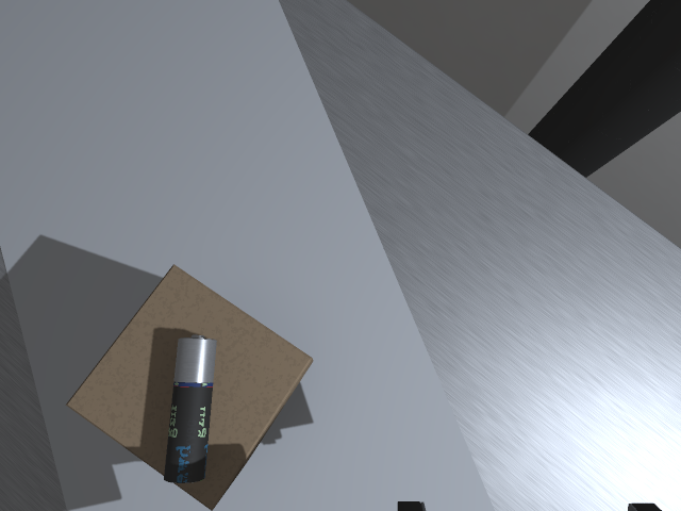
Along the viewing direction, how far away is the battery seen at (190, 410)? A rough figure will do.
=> 7 inches.
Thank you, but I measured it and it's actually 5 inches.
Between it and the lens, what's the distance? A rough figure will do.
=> 5 inches.
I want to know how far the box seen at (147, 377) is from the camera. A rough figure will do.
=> 5 inches.
